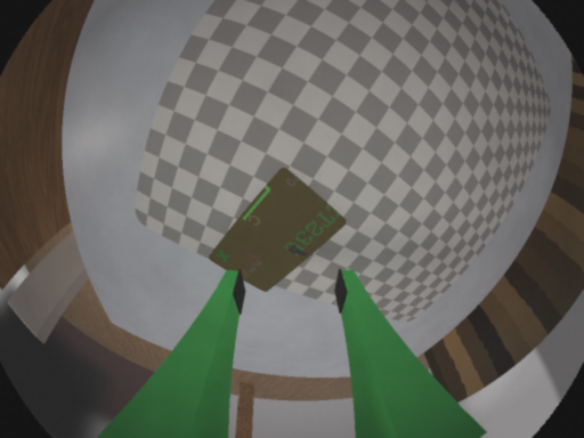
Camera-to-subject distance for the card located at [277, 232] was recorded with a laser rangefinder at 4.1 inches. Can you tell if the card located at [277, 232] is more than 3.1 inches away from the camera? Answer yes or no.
yes
